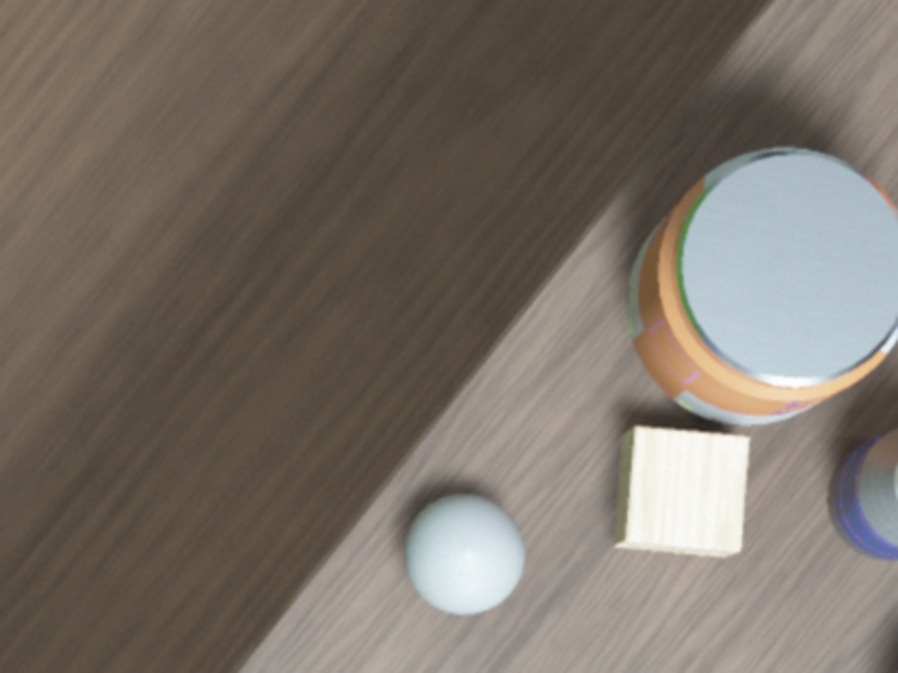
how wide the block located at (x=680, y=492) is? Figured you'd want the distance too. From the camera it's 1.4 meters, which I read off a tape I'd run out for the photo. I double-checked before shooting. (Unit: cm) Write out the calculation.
Depth ≈ 140.0 cm, as given
Edges: (620, 486), (743, 496)
Span in the image = √((743 − 620)² + (496 − 486)²) = 123 px
Focal length ≈ 3920 px
Actual span = depth × span in the image / focal length = 140.0 × 123 / 3920 = 4.4 cm
